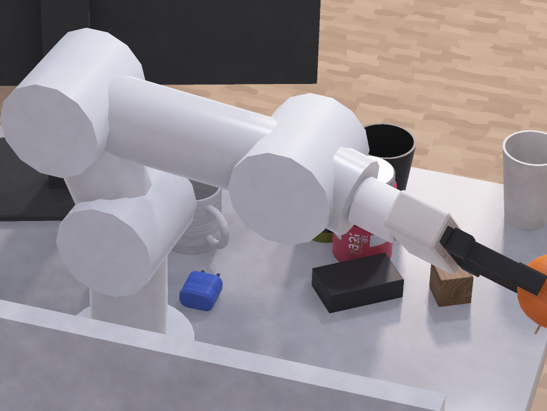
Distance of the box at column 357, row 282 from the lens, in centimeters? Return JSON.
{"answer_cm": 247}

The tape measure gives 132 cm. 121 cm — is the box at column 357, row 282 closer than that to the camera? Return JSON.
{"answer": false}

